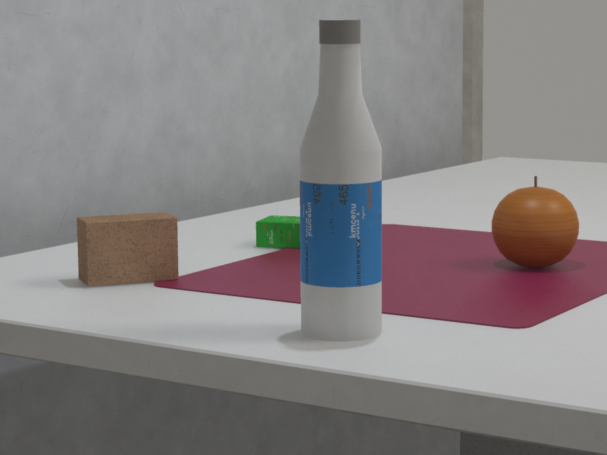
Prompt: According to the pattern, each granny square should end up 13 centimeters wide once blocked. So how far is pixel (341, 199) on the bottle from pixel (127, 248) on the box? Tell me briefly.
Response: 29.9 centimeters

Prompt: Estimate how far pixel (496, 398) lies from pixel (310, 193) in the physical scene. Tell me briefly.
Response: approx 22.7 centimeters

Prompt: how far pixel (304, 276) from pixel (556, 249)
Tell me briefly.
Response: My estimate is 33.5 centimeters.

